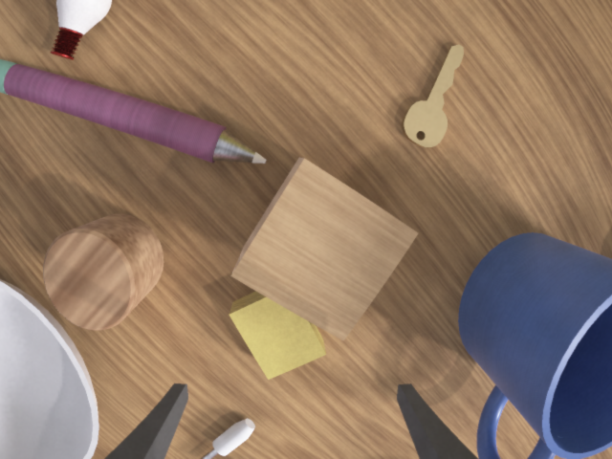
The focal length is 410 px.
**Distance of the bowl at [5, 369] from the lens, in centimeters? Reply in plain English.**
Somewhere near 17.4 centimeters.

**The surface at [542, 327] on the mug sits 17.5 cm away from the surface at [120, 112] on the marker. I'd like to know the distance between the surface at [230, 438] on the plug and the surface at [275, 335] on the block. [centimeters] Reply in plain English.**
Straight line: 6.6 centimeters.

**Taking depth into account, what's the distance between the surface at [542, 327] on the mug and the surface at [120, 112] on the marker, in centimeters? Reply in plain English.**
Straight line: 17.5 centimeters.

